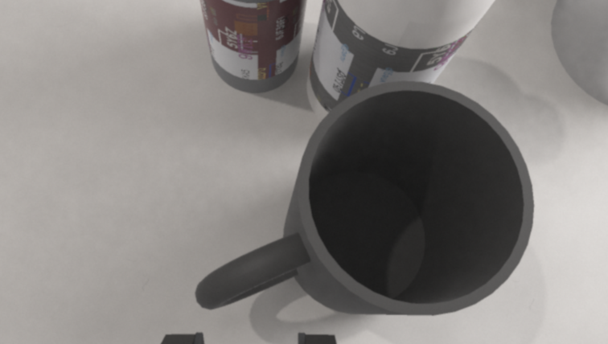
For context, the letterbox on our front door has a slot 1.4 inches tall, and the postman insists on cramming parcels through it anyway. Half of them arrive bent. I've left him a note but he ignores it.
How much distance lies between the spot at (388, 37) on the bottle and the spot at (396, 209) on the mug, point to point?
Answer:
3.8 inches
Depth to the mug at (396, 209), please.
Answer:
9.2 inches
